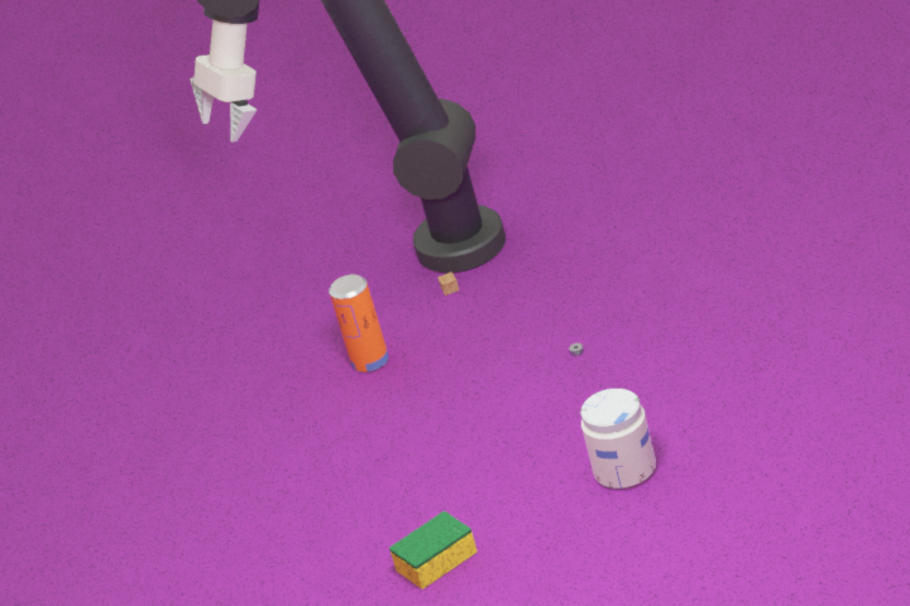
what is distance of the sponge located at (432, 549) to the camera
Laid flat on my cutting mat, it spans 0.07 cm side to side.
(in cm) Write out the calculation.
0.07 cm can't be right, so I'll go by the picture.
Physical span ≈ 6.5 cm
Edges: (419, 528), (448, 571)
Apparent span = √((448 − 419)² + (571 − 528)²) = 52 px
Focal length ≈ 2710 px
Depth = focal length × physical span ÷ apparent span = 2710 × 6.5 ÷ 52 = 338.8 cm
